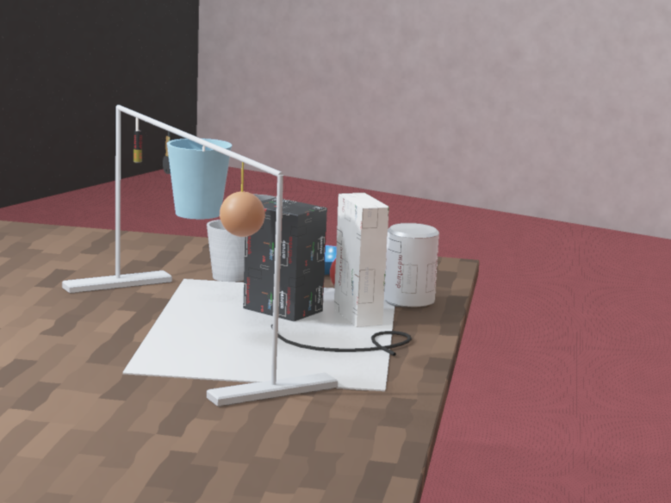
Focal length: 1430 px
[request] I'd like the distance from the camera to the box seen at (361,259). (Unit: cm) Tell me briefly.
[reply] The box seen at (361,259) sits about 194 cm away.
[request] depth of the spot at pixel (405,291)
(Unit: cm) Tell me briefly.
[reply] Around 205 cm.
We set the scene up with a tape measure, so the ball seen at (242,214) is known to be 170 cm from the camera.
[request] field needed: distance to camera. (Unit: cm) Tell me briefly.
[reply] 170 cm, as you mentioned.
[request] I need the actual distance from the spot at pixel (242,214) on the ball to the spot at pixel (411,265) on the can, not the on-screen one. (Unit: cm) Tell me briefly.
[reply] Straight line: 40 cm.
